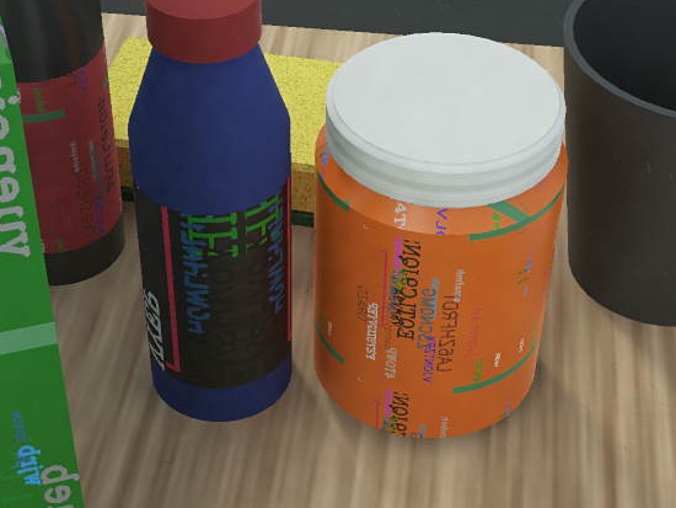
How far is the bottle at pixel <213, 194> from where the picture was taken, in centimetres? 37.7 cm.
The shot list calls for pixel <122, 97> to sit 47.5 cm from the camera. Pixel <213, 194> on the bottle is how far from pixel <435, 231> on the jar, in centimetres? 6 cm.
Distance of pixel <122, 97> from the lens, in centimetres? 51.8 cm.
